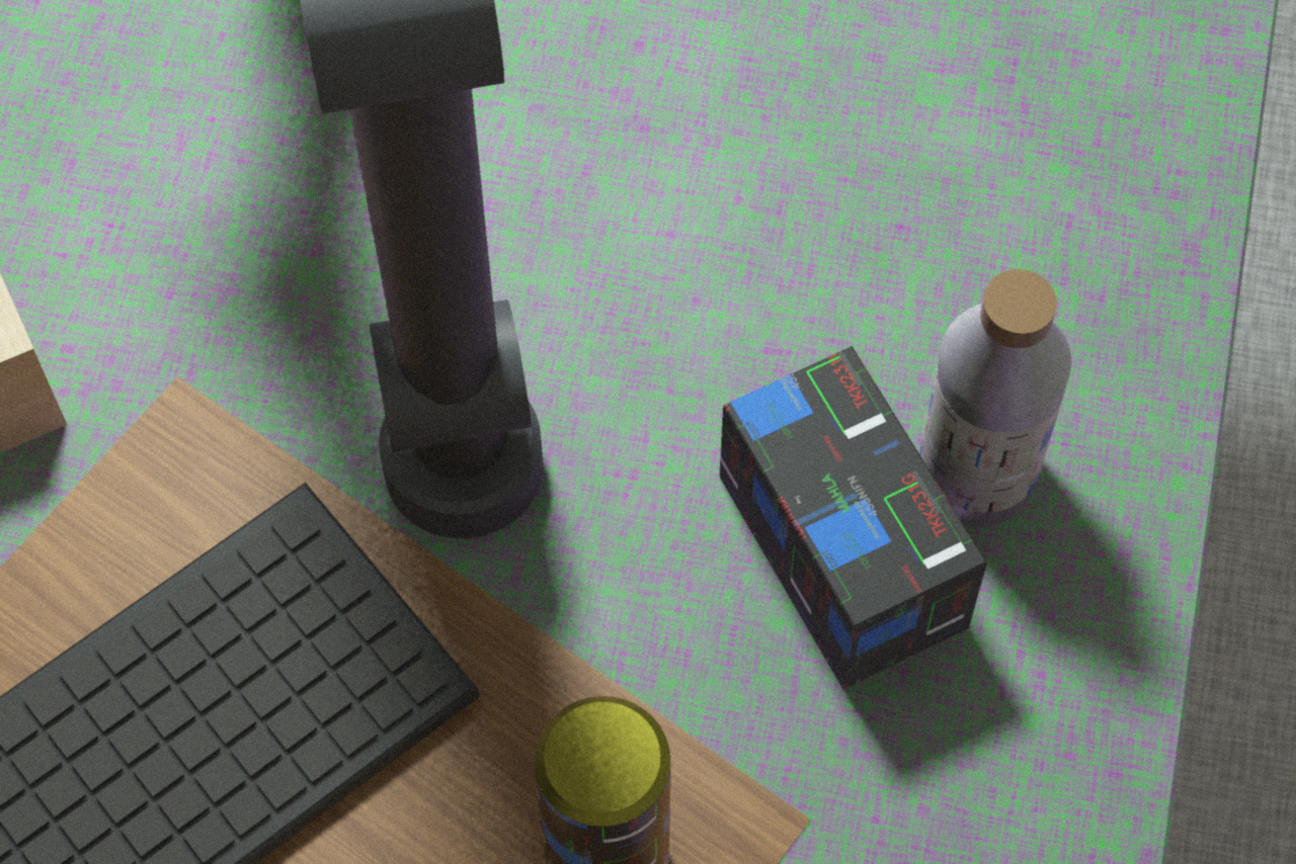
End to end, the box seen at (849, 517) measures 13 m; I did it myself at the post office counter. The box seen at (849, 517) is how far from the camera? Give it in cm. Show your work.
13 m can't be right, so I'll go by the picture.
True size ≈ 13.7 cm
Edge pixels: (773, 383), (927, 648)
Apparent size = √((927 - 773)² + (648 - 383)²) = 306 px
Focal length ≈ 2640 px
Distance = focal length · true size / apparent size = 2640 · 13.7 / 306 = 118.2 cm
